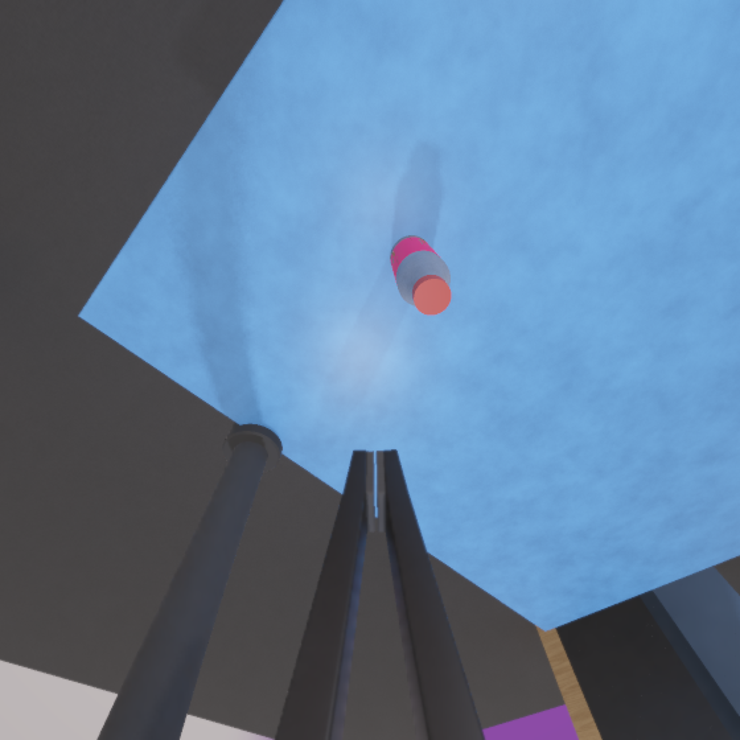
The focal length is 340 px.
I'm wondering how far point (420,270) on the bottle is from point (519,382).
Taking depth into account, point (420,270) on the bottle and point (519,382) are 29.1 centimeters apart.
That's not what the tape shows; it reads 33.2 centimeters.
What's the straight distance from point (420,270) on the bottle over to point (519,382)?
Straight-line distance, point (420,270) on the bottle to point (519,382): 33.2 centimeters.
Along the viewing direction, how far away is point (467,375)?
The z-distance from the camera to point (467,375) is 56 centimeters.
